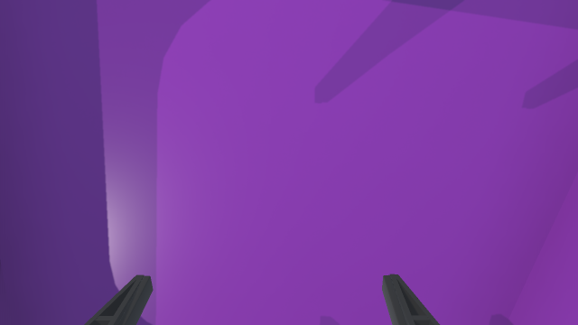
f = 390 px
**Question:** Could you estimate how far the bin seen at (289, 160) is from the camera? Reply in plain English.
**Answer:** Along the camera's viewing axis, the bin seen at (289, 160) is 163 mm out.

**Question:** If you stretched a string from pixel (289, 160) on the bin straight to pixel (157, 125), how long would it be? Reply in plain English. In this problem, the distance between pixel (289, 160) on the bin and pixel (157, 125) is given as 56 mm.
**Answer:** Measured in 3D, the distance from pixel (289, 160) on the bin to pixel (157, 125) is 56 mm.

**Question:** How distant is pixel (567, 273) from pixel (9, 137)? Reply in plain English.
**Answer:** As the crow flies, pixel (9, 137) to pixel (567, 273) is 237 mm.

